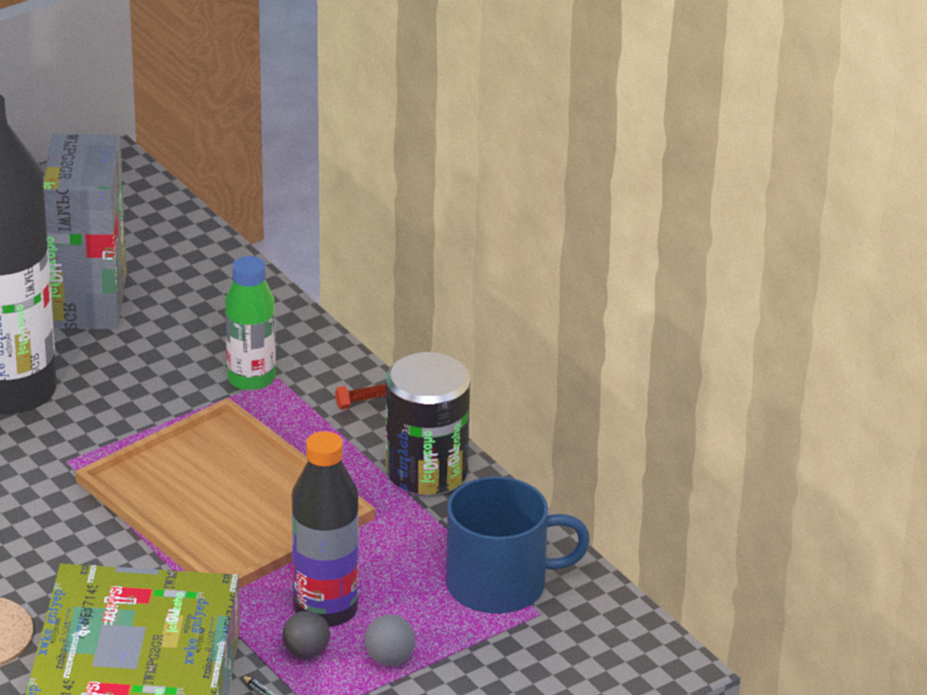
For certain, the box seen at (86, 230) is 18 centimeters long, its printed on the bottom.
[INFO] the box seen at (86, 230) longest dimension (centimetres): 18
